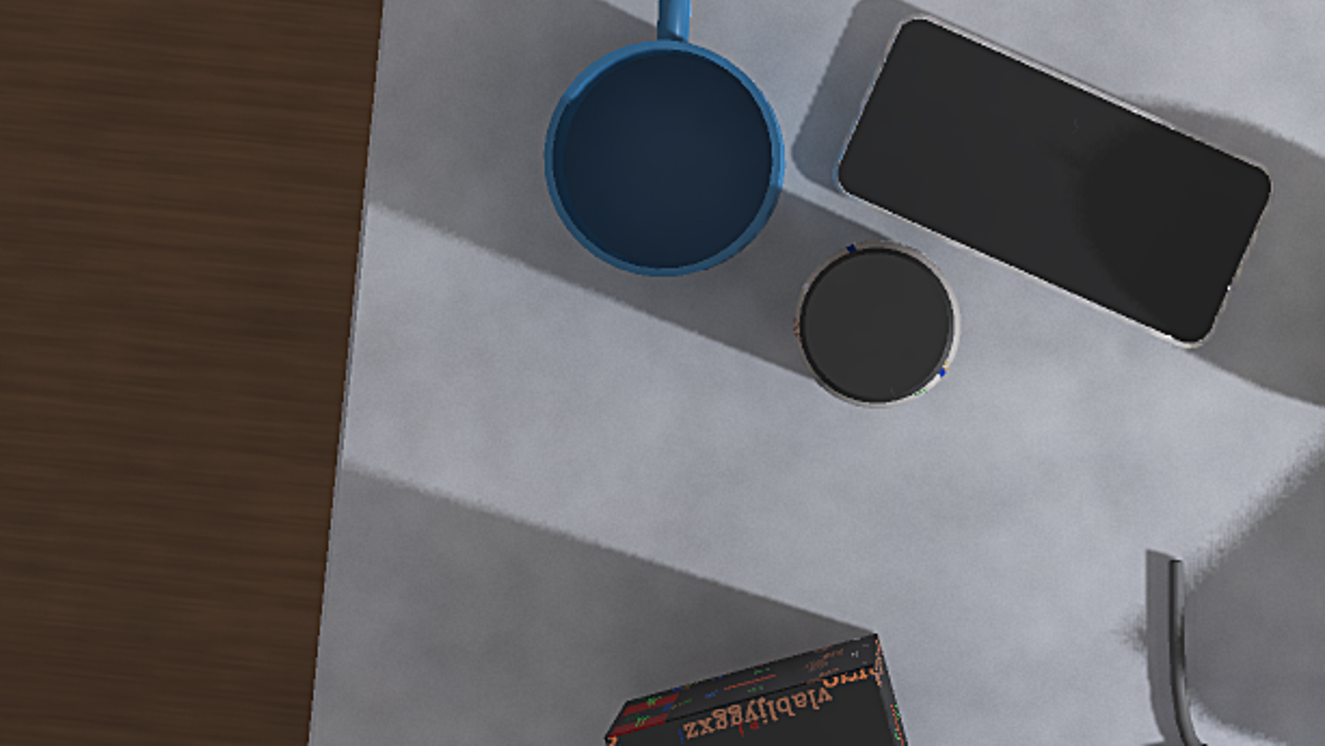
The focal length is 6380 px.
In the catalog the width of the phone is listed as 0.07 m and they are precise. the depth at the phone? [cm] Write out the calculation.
Real size = 7.0 cm, as given
Edges: (1014, 270), (1095, 89)
Apparent size = √((1095 - 1014)² + (270 - 89)²) = 198 px
Depth = focal length · real size / apparent size = 6380 · 7.0 / 198 = 225.6 cm
